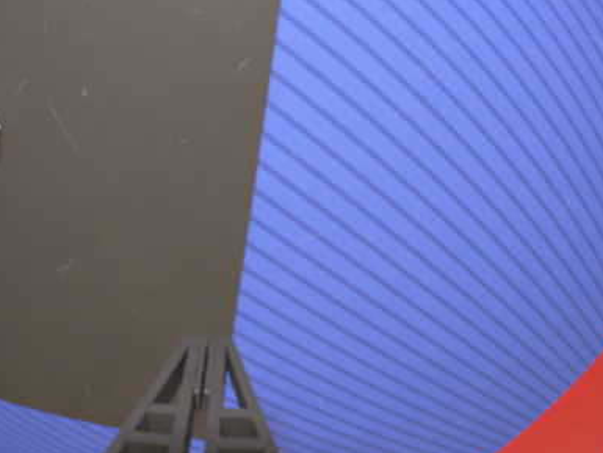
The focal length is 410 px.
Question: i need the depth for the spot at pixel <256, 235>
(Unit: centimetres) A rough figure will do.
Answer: 25 cm

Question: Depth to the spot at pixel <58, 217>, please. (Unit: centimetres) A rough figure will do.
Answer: 22 cm

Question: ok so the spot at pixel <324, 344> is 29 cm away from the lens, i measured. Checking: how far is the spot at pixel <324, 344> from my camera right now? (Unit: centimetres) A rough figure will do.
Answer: 29 cm

